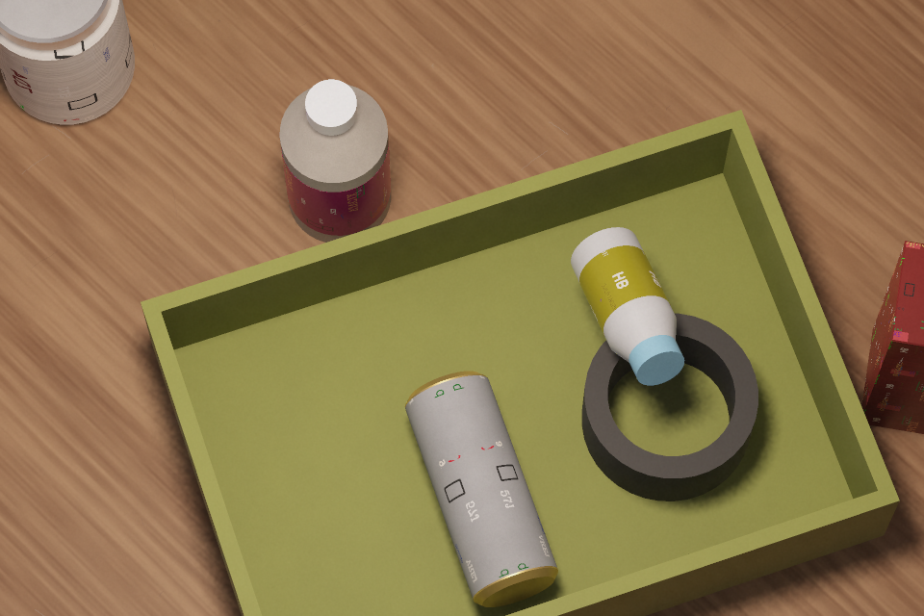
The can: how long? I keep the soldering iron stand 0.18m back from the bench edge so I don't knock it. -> It measures roughly 0.14m.
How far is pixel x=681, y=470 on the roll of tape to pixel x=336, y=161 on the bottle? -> 0.27m
